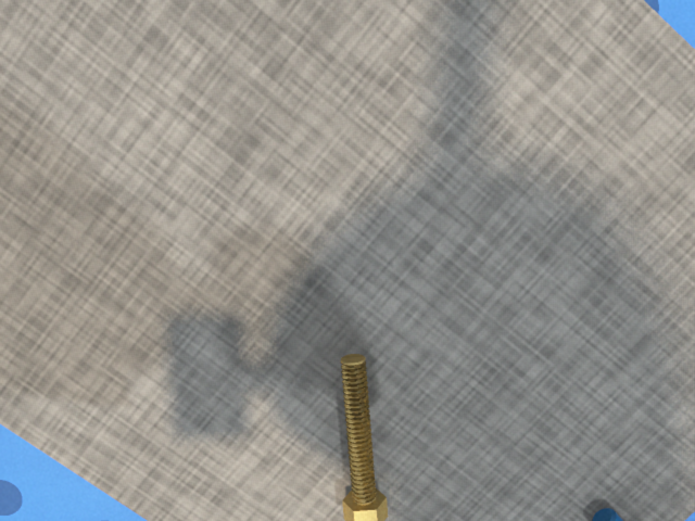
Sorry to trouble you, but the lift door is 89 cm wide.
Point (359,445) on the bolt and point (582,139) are 11.4 cm apart.
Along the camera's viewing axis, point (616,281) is 20.9 cm out.
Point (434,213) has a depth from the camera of 20.3 cm.
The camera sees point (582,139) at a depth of 19.8 cm.
